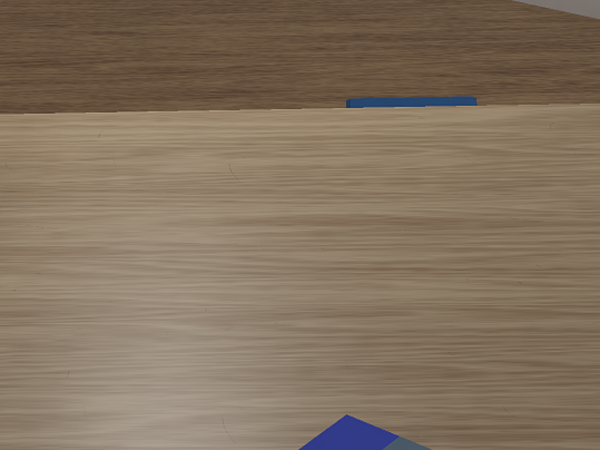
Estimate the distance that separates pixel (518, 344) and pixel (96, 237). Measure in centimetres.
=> ~22 centimetres.
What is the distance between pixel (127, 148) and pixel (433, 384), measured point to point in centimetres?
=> ~27 centimetres.
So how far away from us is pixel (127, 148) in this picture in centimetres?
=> ~125 centimetres.
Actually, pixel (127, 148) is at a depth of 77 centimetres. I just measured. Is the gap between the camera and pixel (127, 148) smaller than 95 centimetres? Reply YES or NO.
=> YES.
